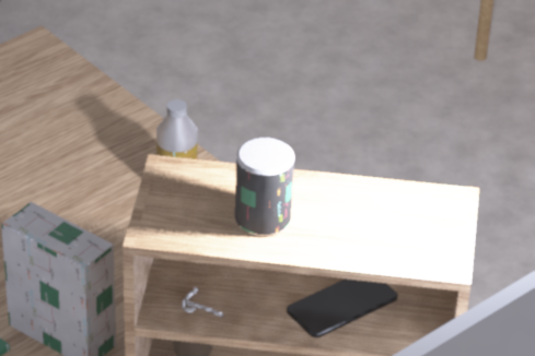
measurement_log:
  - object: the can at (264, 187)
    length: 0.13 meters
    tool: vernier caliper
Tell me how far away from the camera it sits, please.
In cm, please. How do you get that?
Physical span ~ 13.0 cm (from the question)
Edge pixels: (261, 235), (266, 138)
Span in pixels = sqrt((266 - 261)**2 + (235 - 138)**2) = 97 px
Focal length ~ 2040 px
Depth = focal length * physical span / span in pixels = 2040 * 13.0 / 97 = 273.4 cm
